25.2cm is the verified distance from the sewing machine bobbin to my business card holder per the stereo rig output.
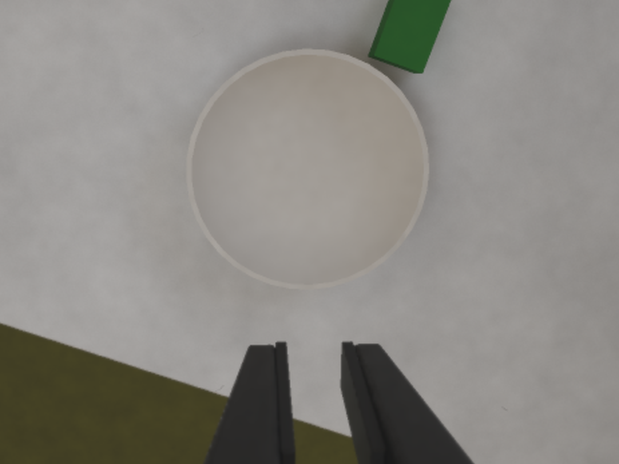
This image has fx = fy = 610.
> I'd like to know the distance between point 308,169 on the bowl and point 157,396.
around 118.8cm
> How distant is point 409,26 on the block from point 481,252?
around 14.8cm
